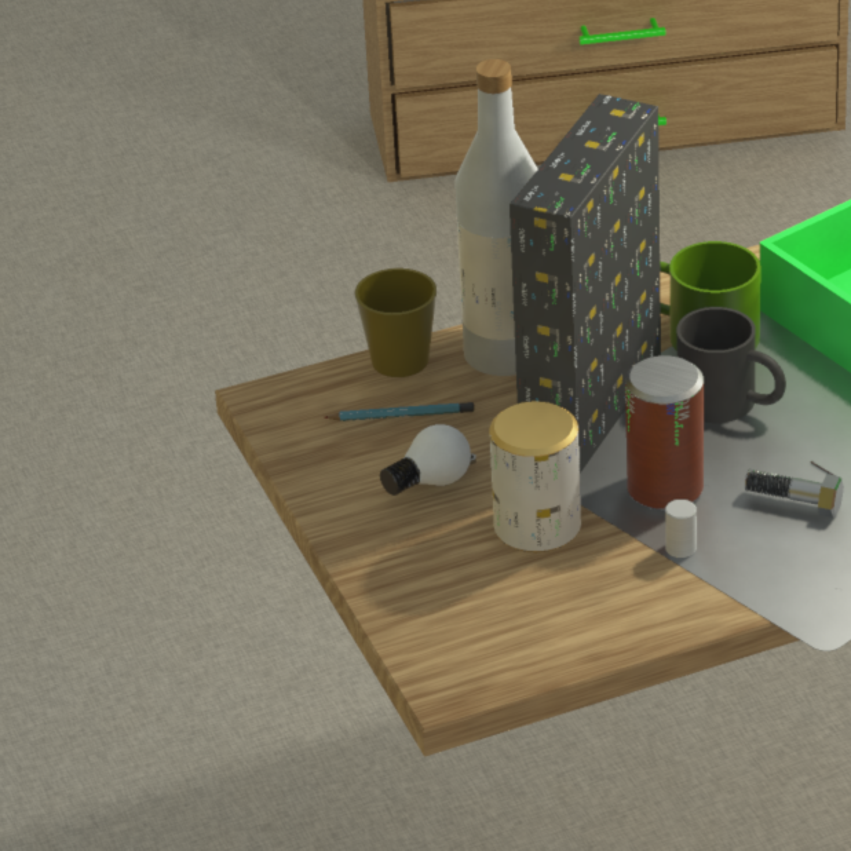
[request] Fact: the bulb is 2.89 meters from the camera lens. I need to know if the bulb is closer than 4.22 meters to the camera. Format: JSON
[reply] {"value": true}
